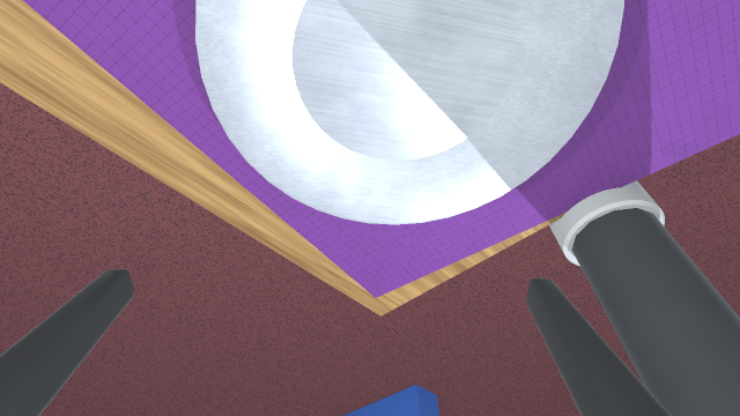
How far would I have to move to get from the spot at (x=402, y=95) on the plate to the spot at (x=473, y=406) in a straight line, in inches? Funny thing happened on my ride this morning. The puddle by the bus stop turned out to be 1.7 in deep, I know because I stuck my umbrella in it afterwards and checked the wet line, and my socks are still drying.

94.7

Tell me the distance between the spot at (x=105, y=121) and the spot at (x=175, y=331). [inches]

63.9

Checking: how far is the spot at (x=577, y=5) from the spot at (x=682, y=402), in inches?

9.8

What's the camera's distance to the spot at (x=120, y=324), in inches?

65

